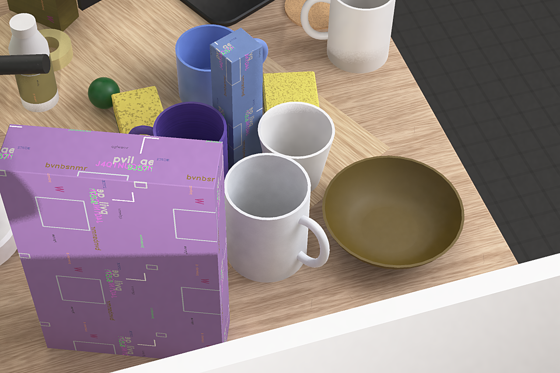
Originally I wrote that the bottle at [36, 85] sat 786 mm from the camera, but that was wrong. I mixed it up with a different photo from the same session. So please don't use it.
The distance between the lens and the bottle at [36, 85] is 1268 mm.
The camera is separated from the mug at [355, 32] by 1304 mm.
